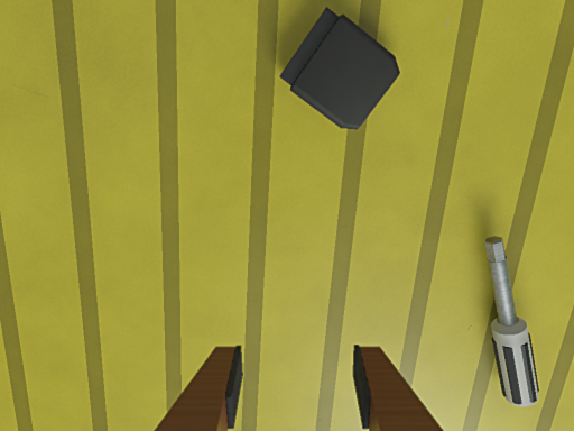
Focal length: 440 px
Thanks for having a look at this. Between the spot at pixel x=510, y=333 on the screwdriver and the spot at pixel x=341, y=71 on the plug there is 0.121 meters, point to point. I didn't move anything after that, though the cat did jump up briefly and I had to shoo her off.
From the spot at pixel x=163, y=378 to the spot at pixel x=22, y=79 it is 0.132 meters.
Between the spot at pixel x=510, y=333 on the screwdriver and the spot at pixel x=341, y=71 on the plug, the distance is 0.121 meters.
